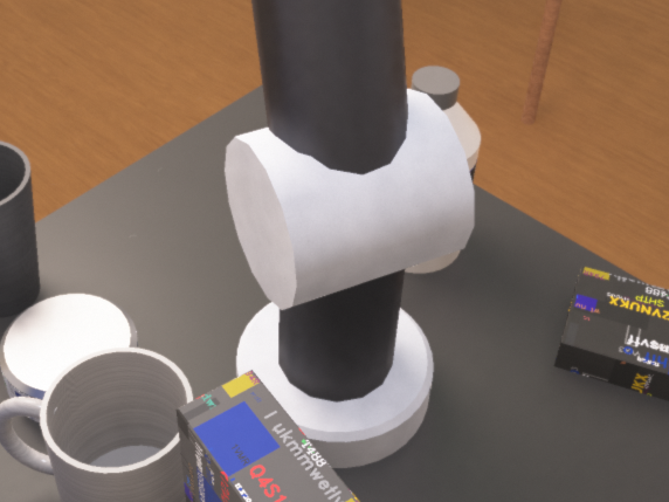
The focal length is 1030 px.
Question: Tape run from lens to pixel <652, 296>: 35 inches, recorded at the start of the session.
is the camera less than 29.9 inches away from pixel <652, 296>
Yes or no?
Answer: No.

